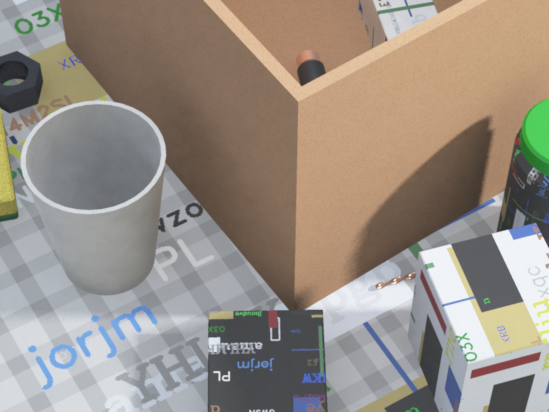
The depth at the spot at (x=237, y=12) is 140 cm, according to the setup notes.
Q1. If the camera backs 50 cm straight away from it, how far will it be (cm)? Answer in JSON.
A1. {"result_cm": 190}

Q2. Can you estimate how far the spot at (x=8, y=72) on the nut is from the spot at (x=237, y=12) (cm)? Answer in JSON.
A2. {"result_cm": 21.6}

